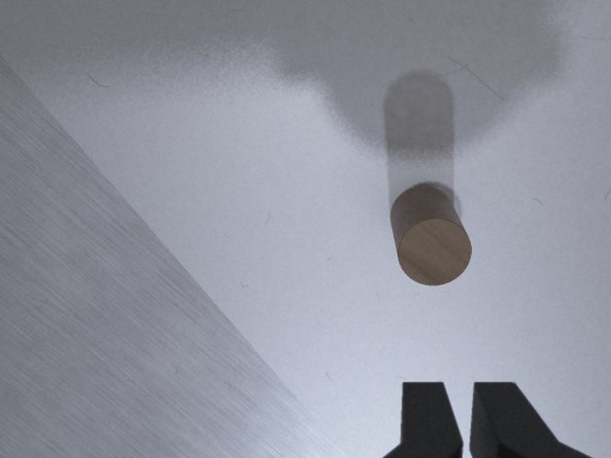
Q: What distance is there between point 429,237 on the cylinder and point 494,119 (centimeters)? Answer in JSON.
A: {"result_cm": 7.9}
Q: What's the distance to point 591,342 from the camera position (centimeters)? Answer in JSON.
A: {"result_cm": 39.4}
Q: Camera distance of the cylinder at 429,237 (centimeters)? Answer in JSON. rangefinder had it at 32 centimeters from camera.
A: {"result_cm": 32}
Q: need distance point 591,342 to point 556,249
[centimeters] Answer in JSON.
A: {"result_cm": 6.4}
